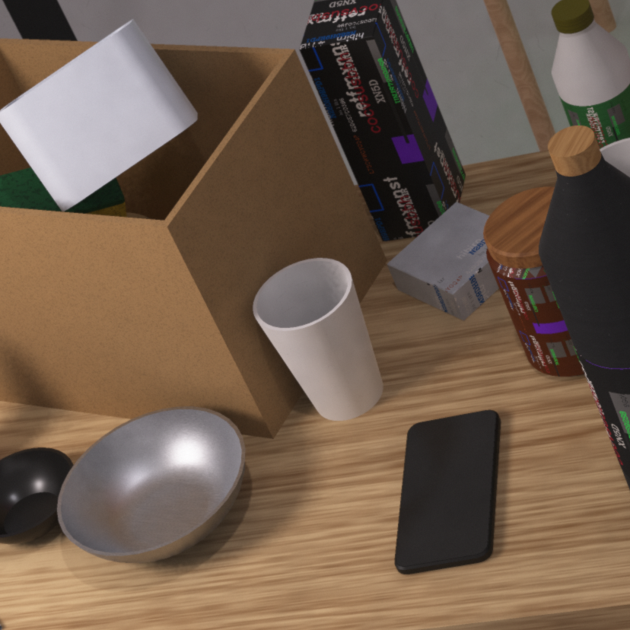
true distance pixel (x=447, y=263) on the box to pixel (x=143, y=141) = 0.9 feet
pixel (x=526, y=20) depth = 12.6 feet
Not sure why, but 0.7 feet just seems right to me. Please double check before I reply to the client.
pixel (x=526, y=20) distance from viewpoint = 12.6 feet
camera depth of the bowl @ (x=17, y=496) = 6.6 feet
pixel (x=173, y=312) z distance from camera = 6.3 feet
